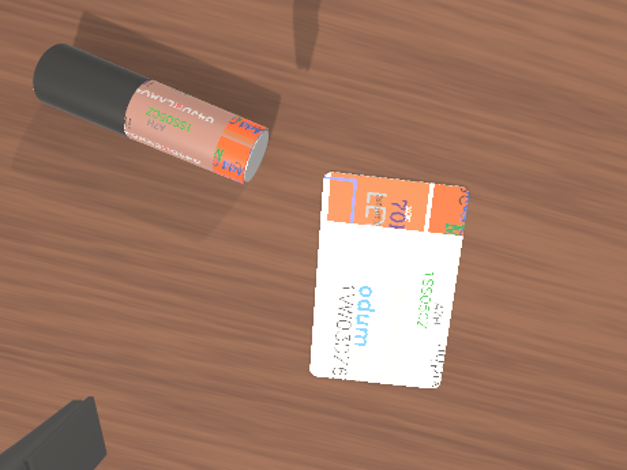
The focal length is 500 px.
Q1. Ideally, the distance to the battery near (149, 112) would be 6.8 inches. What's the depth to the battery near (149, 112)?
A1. 6.6 inches

